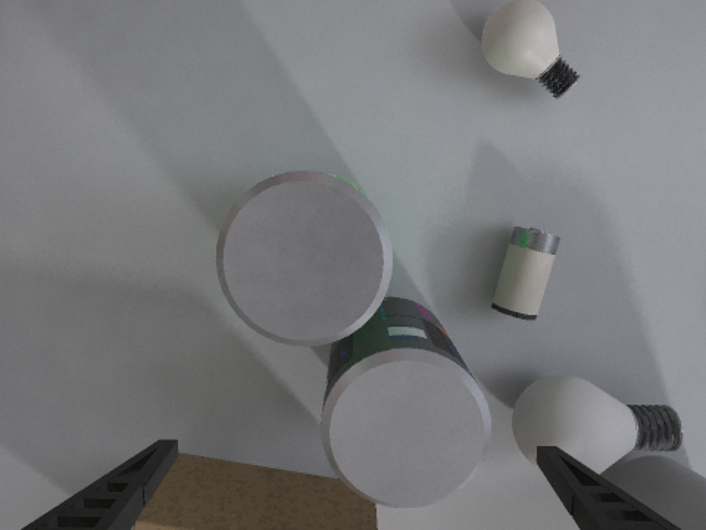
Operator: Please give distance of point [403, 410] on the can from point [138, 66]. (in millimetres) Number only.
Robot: 246
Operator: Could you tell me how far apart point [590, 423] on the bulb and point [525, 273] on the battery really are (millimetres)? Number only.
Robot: 85
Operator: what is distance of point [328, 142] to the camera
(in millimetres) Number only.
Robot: 320
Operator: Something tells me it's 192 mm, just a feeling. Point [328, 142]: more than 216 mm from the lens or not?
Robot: Yes
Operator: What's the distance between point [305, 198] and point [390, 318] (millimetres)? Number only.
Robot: 92
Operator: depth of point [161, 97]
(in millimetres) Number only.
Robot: 316
